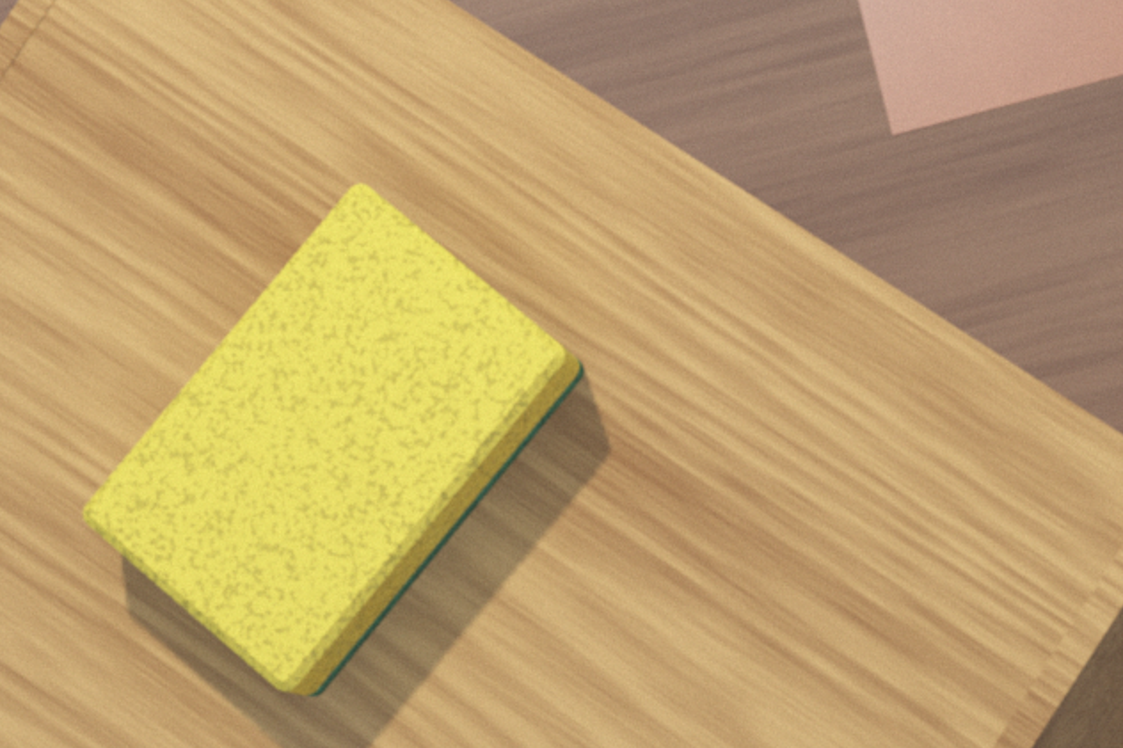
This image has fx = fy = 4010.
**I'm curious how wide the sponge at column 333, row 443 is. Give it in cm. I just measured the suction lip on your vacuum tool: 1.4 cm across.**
6.4 cm.

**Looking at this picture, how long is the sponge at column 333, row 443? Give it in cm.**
9.3 cm.

